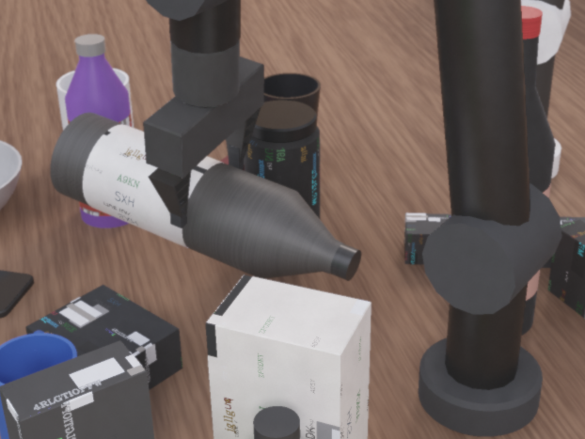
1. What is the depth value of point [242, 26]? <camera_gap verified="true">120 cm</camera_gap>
120 cm from the camera.
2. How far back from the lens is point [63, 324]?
The depth is 65.2 cm.
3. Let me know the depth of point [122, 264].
77.1 cm.
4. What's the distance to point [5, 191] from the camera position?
79.5 cm.
